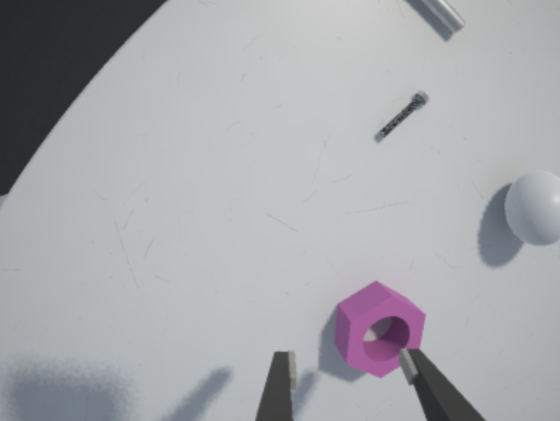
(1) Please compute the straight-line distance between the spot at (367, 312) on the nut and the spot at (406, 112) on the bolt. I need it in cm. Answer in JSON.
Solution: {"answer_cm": 9.1}
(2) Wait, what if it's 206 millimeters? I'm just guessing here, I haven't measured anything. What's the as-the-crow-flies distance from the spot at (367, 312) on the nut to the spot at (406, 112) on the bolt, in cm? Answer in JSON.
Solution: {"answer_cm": 9.1}
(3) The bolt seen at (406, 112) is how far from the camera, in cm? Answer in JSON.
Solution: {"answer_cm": 16.6}
